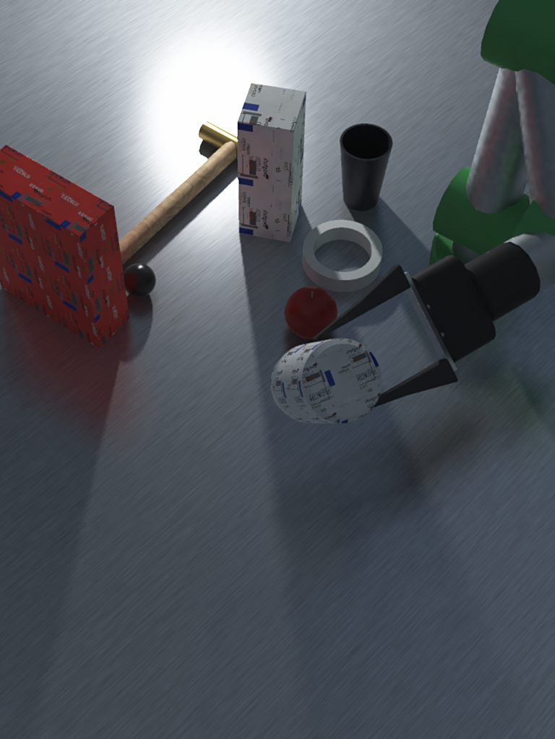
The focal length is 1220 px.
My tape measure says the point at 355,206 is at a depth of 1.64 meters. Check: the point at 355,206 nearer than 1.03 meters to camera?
nope
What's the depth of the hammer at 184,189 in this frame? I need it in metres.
1.63 meters
